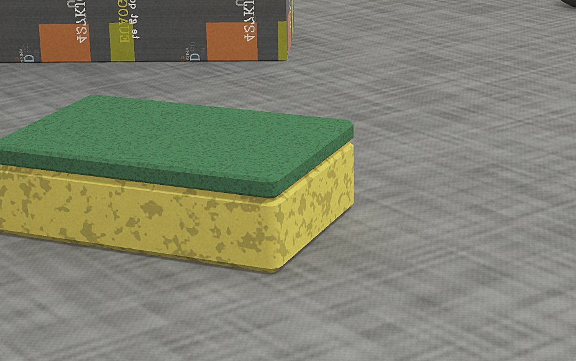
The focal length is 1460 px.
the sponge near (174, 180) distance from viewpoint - 41.6 centimetres
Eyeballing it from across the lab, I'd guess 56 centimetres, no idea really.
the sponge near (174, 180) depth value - 41.6 centimetres
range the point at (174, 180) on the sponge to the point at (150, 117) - 5.4 centimetres
